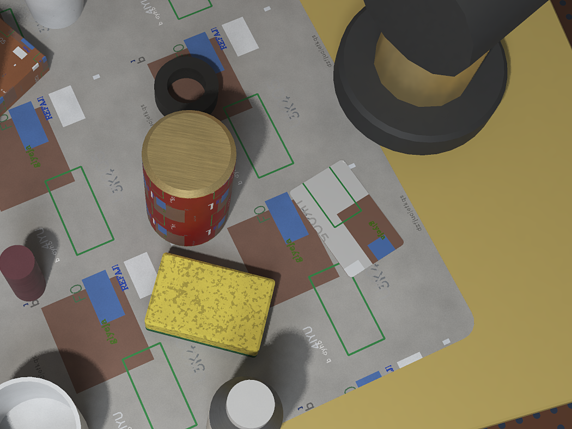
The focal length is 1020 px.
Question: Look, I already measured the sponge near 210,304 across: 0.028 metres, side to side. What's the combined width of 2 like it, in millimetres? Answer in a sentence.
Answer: Going by the figure you gave, it's 56 mm.

